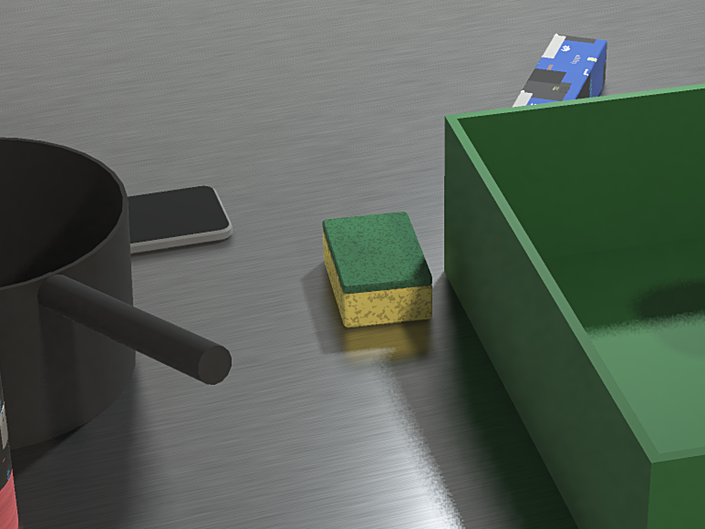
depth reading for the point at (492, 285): 1.36 m.
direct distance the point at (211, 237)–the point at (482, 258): 0.24 m.
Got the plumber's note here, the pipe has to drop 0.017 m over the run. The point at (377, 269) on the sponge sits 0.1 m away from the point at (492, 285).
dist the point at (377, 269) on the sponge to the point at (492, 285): 0.1 m.
